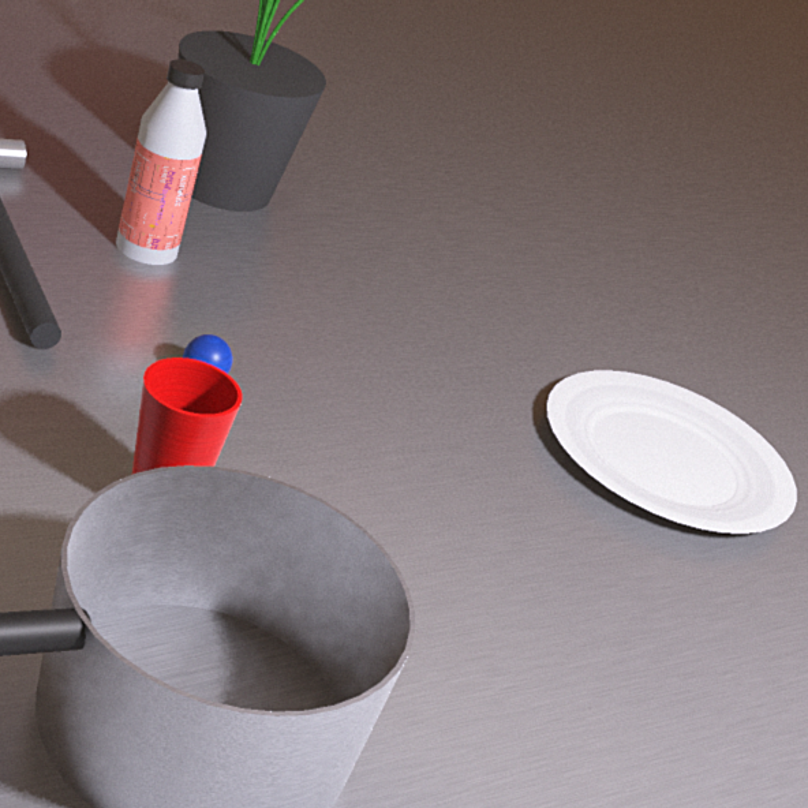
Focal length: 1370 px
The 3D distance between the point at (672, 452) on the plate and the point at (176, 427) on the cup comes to 521 mm.
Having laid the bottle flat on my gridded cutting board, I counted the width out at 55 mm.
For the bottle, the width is 55 mm.
